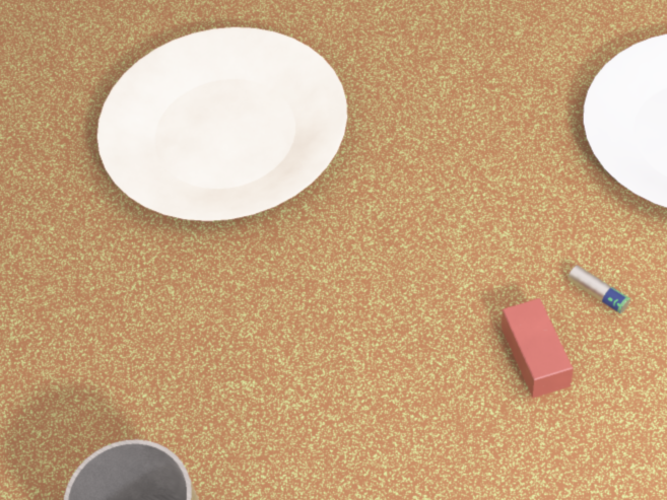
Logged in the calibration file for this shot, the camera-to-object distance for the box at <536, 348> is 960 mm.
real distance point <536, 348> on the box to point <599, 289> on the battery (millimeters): 81
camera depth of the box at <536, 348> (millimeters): 960
